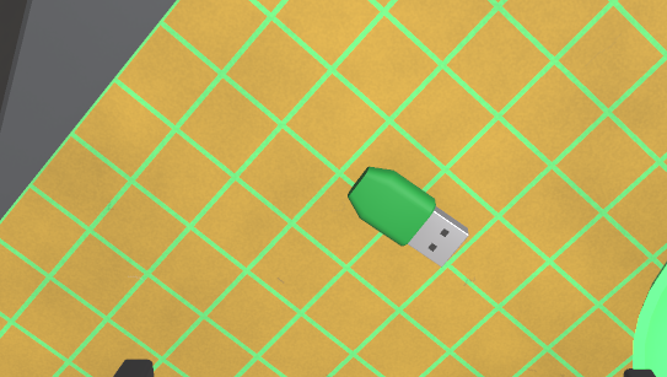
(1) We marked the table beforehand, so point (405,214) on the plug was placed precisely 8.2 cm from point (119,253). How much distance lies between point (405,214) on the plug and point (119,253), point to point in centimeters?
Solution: 8.2
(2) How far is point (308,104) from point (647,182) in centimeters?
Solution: 9.2
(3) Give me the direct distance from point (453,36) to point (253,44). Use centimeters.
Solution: 5
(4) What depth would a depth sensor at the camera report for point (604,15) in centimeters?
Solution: 18.8
